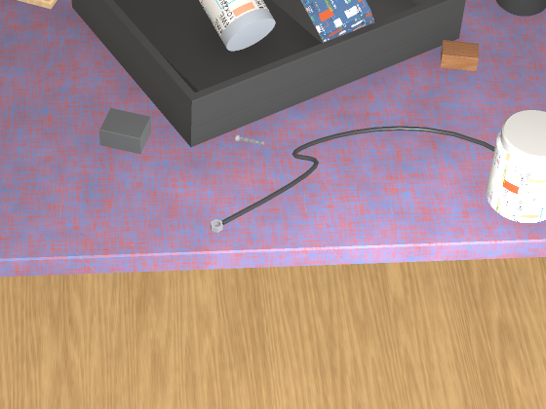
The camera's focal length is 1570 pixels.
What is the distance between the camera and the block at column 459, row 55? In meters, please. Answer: The camera sees the block at column 459, row 55 at a depth of 1.96 meters.
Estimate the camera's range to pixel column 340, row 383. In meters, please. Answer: In camera coordinates, pixel column 340, row 383 has a depth of 2.56 meters.
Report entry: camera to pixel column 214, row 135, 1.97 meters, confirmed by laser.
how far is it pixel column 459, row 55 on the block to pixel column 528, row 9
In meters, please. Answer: A straight line from pixel column 459, row 55 on the block to pixel column 528, row 9 would be 0.15 meters long.
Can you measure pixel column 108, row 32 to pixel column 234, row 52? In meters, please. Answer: The 3D distance between pixel column 108, row 32 and pixel column 234, row 52 comes to 0.17 meters.
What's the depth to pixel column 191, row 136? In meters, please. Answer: The depth of pixel column 191, row 136 is 1.95 meters.
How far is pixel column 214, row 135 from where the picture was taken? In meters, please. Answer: Pixel column 214, row 135 is at a depth of 1.97 meters.
